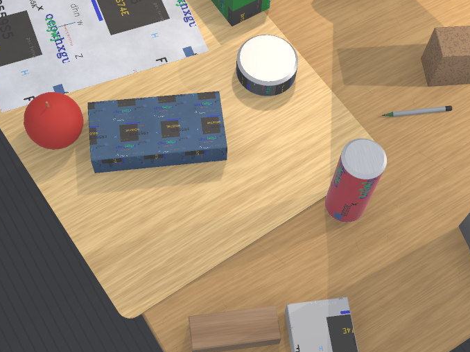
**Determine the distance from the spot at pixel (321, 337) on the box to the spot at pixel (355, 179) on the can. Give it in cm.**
~18.8 cm

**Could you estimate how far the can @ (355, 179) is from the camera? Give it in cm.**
~80.8 cm

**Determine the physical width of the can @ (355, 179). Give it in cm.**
~5 cm

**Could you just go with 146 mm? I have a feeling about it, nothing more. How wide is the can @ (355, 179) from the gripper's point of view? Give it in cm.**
~5 cm

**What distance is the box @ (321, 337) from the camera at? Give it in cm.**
~83 cm

